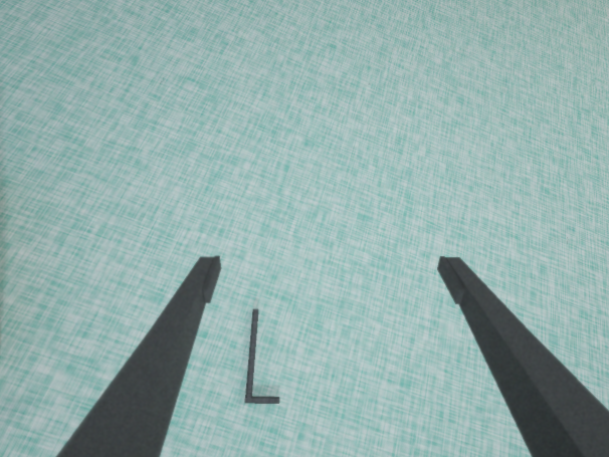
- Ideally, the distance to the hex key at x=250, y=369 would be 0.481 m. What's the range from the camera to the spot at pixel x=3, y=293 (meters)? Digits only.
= 0.198
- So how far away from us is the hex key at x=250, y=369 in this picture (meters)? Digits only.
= 0.21
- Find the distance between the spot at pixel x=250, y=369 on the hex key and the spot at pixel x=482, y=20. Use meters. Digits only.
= 0.405
